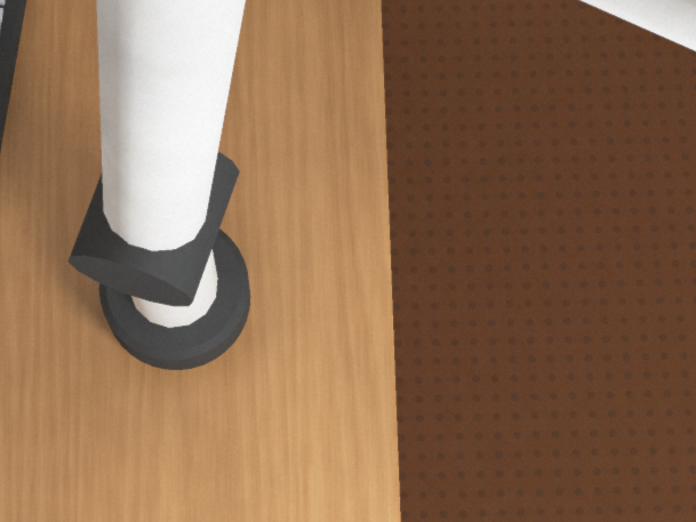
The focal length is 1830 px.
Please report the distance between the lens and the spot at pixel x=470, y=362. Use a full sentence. The z-distance from the camera to the spot at pixel x=470, y=362 is 69 inches.
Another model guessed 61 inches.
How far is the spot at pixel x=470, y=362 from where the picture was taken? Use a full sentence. The distance between the lens and the spot at pixel x=470, y=362 is 69 inches.
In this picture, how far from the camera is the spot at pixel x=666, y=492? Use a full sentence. Seen from the camera, the spot at pixel x=666, y=492 lies at a depth of 68 inches.
